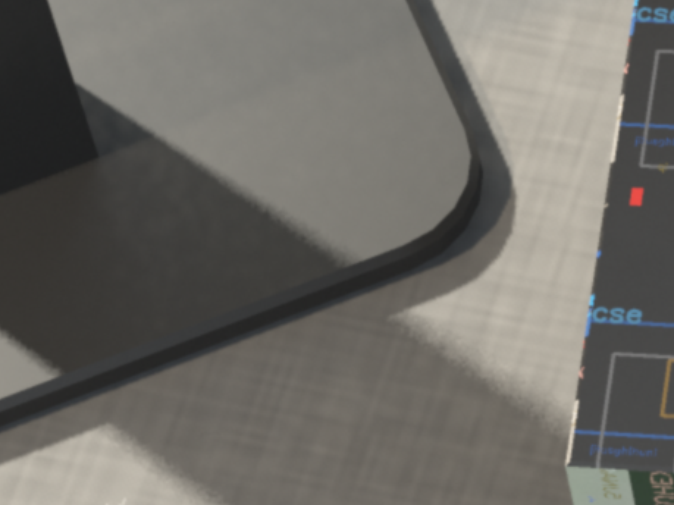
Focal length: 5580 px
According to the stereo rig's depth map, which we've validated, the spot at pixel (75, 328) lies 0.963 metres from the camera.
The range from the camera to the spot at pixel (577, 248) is 0.966 metres.
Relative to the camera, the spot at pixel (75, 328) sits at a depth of 0.963 metres.
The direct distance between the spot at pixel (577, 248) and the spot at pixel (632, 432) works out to 0.17 metres.
